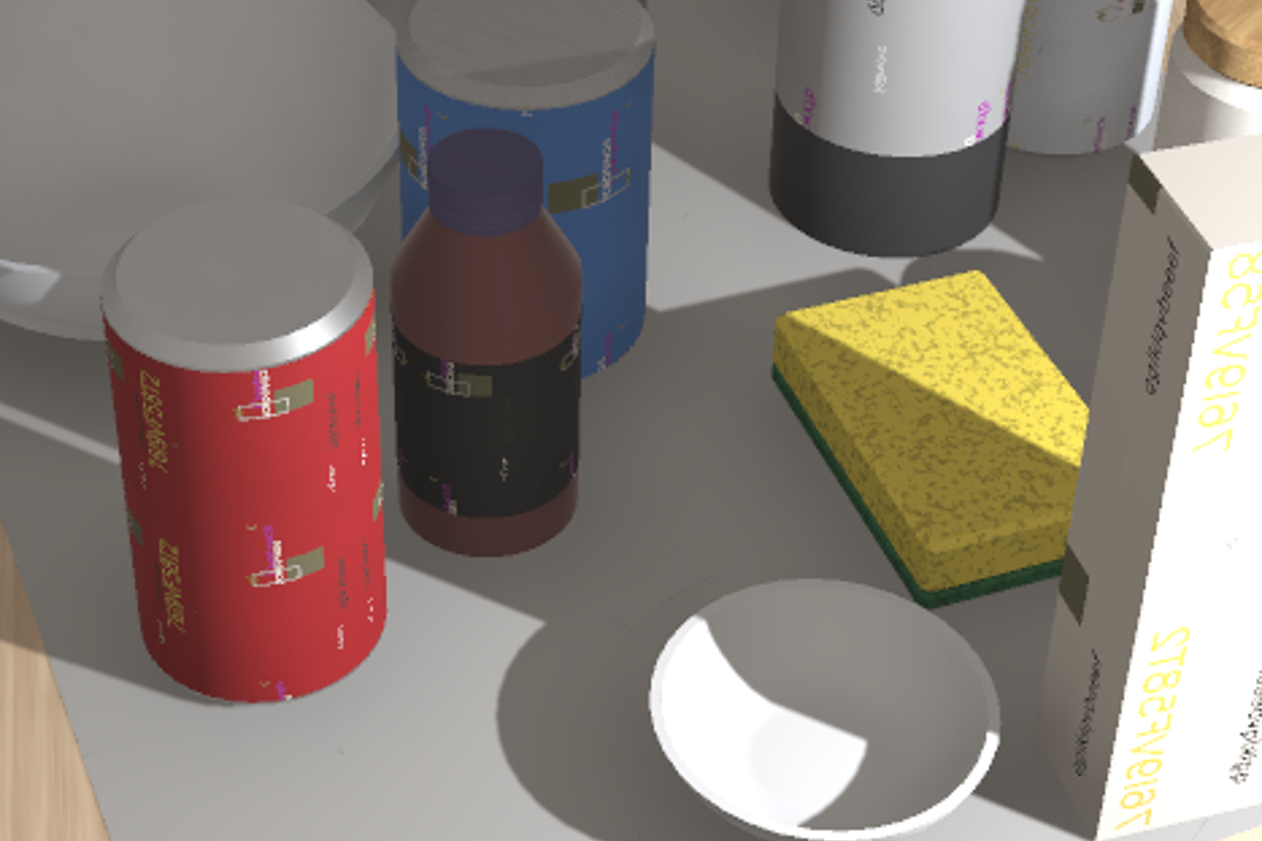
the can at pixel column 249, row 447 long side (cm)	13
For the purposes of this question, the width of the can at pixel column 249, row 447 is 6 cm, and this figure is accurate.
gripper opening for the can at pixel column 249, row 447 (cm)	6
